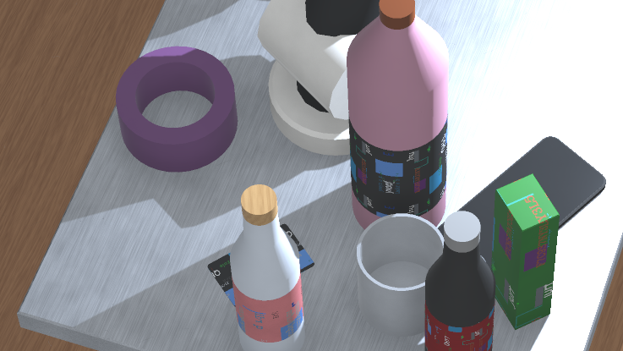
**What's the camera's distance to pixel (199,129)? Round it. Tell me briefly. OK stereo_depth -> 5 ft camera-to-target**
The stated value is 5 ft.

